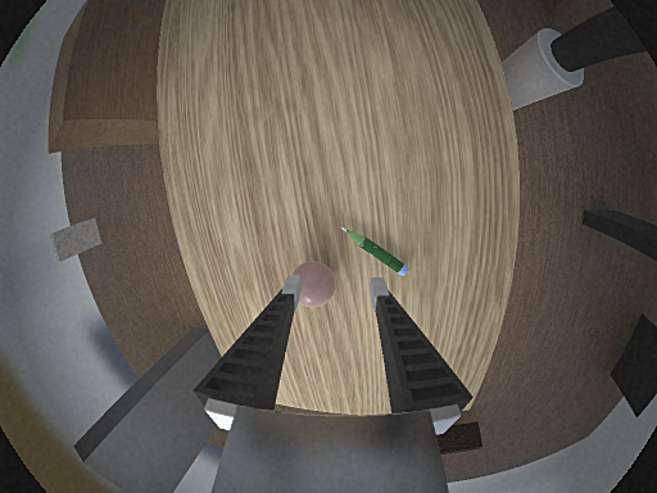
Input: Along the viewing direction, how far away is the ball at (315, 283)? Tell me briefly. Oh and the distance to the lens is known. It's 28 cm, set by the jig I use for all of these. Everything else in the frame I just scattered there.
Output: Depth: 28 cm.
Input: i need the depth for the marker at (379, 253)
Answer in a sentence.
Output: The depth is 29.3 cm.
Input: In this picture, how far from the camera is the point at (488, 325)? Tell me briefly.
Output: Depth: 30.3 cm.
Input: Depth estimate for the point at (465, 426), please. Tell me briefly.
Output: 154.2 cm.
